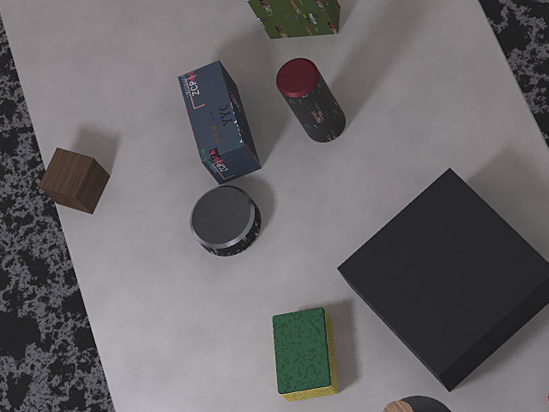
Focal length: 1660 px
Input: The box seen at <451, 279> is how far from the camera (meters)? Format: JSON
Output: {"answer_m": 1.9}
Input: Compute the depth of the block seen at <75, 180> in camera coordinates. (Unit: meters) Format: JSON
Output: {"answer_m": 2.11}
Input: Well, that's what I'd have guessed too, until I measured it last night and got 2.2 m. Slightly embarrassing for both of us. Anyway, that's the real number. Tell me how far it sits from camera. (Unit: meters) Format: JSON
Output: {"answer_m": 2.2}
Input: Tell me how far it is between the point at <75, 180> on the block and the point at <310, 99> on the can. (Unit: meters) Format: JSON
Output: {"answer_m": 0.35}
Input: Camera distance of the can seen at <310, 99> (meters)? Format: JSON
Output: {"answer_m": 2.07}
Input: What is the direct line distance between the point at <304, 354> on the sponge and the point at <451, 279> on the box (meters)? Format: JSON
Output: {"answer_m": 0.2}
